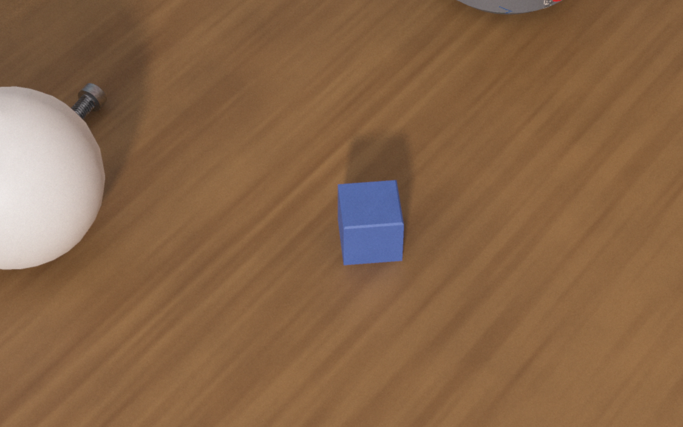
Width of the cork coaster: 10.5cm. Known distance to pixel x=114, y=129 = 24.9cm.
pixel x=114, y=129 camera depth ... 24.9cm
